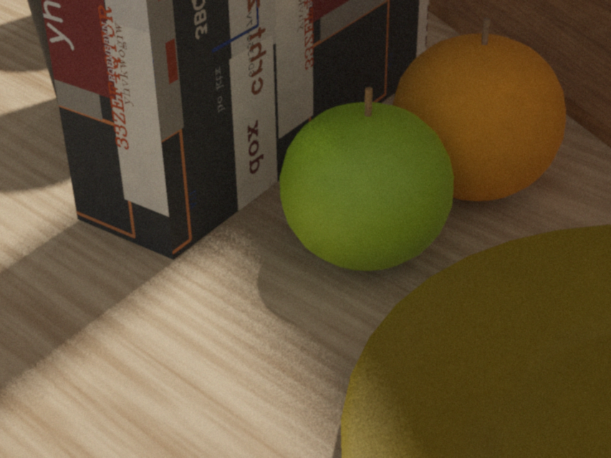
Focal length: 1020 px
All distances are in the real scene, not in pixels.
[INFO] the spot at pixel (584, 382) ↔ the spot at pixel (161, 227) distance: 6 inches
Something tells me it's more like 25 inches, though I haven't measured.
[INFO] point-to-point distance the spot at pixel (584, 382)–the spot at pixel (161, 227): 6 inches
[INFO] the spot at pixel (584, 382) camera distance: 13 inches
